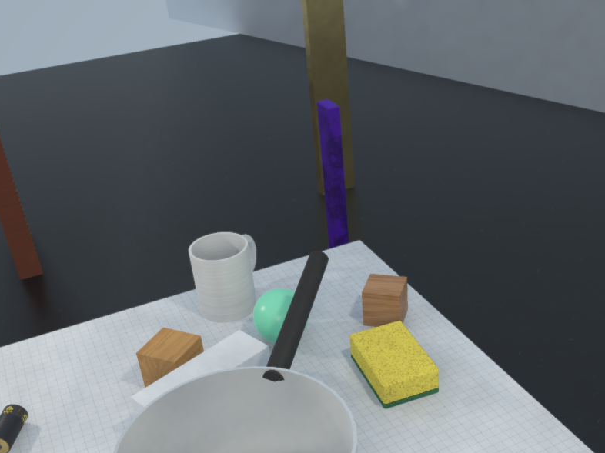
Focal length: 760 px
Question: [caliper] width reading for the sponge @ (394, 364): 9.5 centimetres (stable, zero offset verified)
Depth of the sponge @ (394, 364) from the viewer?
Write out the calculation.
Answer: Physical size = 9.5 cm (as stated)
Opposite edges: (366, 381), (420, 346)
Size in the image = sqrt((420 - 366)**2 + (381 - 346)**2) = 64 px
Distance = focal length * physical size / size in the image = 760 * 9.5 / 64 = 112.8 cm
